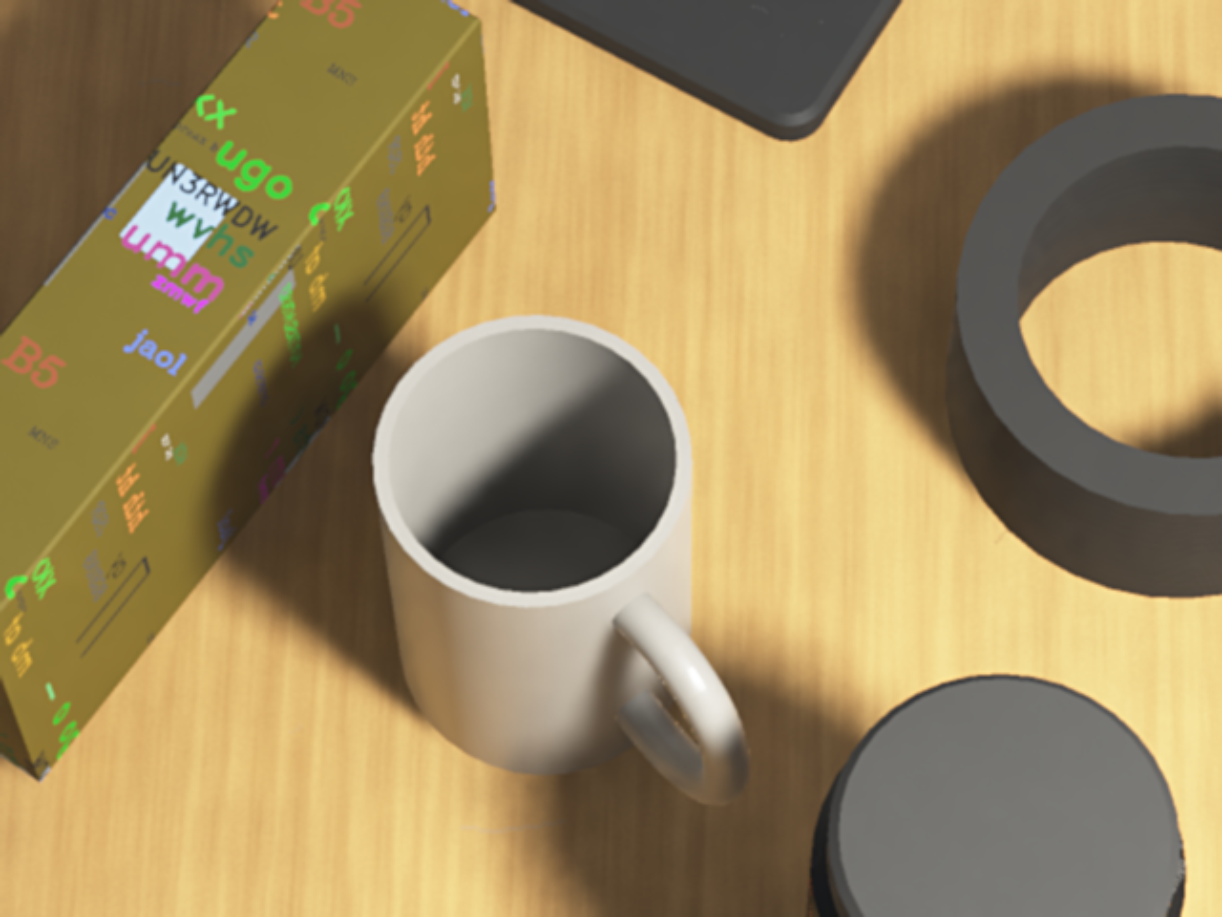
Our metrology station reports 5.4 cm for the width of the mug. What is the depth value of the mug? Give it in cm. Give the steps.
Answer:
Physical size = 5.4 cm (from the question)
Edges: (394, 603), (691, 547)
Size in pixels = √((691 - 394)² + (603 - 547)²) = 302 px
Focal length ≈ 4660 px
Distance = focal length · physical size / size in pixels = 4660 · 5.4 / 302 = 83.3 cm
